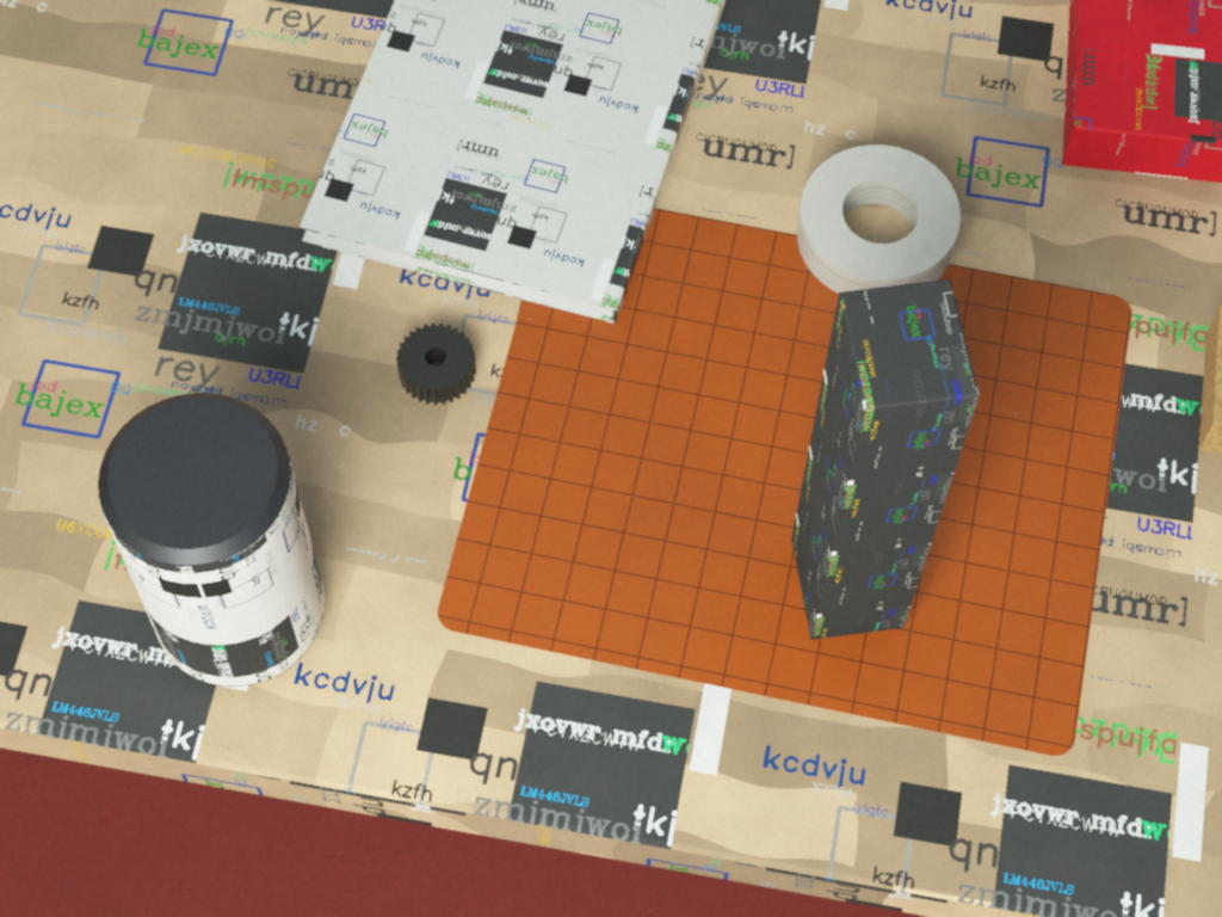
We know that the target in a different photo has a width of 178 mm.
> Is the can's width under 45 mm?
No
